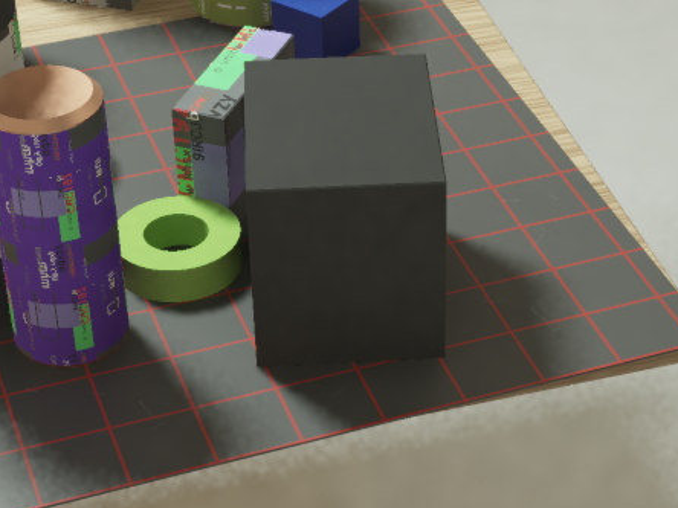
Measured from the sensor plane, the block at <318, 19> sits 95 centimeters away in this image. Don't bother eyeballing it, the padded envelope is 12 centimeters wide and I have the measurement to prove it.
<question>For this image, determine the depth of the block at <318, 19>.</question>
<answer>I'll go with the given 95 centimeters.</answer>
